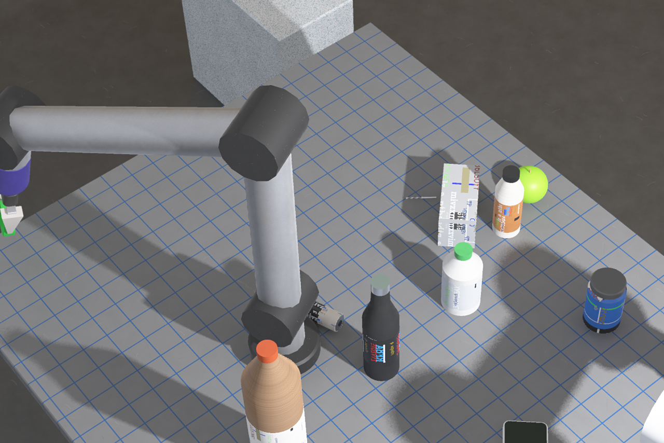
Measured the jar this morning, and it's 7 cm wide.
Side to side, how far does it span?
7 cm

